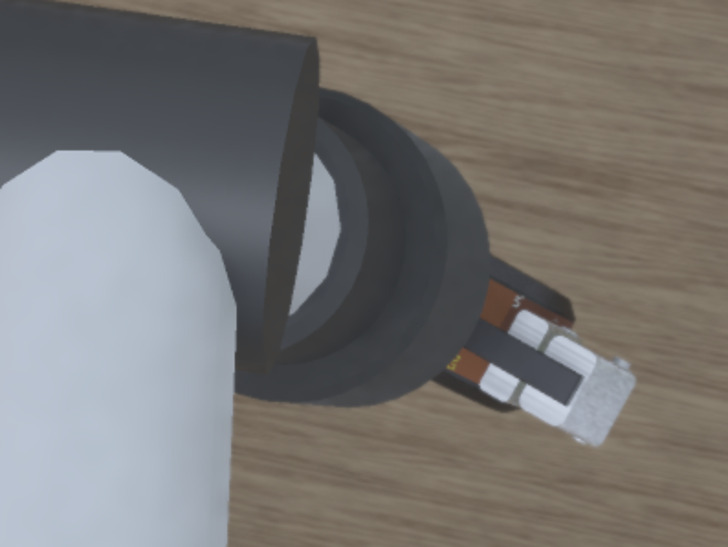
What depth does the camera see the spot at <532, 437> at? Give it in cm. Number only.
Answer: 171.5
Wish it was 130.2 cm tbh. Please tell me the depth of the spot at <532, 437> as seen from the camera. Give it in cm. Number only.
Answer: 171.5
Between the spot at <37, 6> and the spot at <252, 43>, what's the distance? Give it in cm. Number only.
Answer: 3.6
